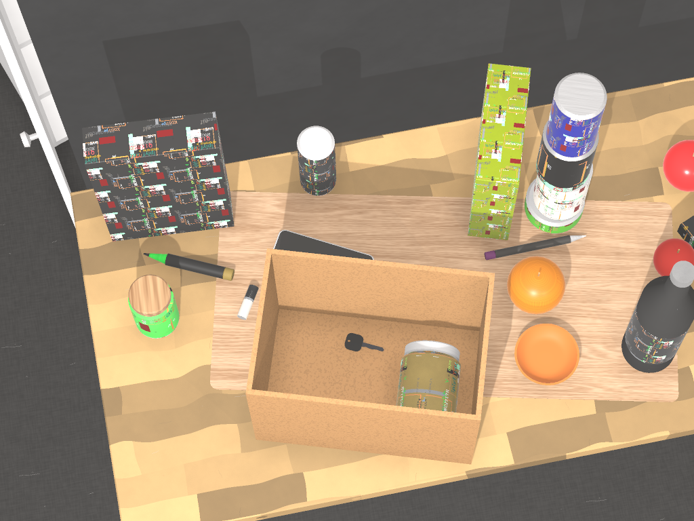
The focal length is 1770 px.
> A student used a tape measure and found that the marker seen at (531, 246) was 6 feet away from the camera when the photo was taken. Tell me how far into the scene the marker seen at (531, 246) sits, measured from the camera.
6 feet
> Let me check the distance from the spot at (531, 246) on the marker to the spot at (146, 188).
1.3 feet
